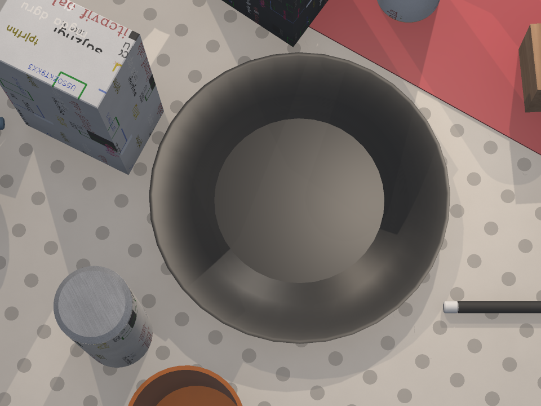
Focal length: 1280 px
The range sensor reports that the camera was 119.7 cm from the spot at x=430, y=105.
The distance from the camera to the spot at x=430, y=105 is 119.7 cm.
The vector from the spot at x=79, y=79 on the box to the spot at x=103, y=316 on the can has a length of 18.7 cm.
